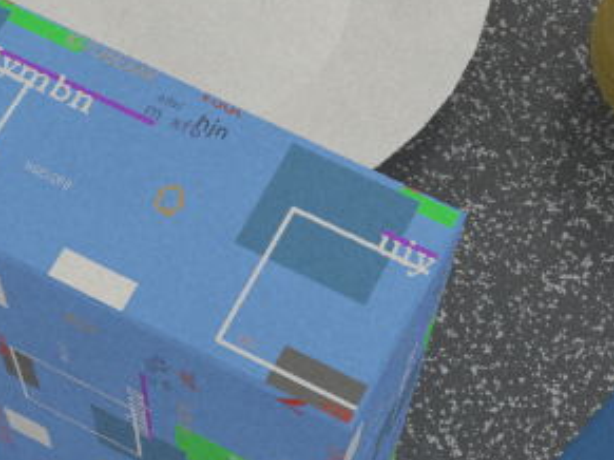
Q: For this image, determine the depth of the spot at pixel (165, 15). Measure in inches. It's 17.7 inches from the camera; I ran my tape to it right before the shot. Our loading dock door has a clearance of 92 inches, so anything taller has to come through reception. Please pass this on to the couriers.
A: The depth of the spot at pixel (165, 15) is 17.7 inches.
